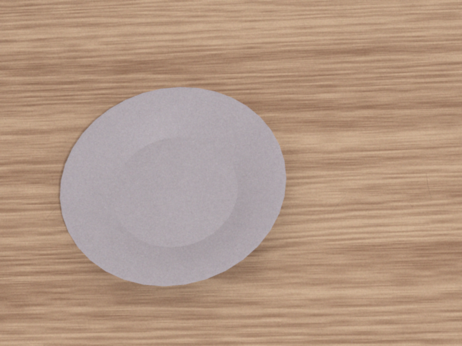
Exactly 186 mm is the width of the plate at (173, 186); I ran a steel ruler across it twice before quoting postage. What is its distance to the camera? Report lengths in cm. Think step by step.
Physical size: about 18.6 cm (from the question)
Edges: (62, 214), (283, 158)
Size in the image = sqrt((283 - 62)^2 + (214 - 158)^2) = 228 px
Focal length: about 810 px
Depth = focal length * physical size / size in the image = 810 * 18.6 / 228 = 66.1 cm
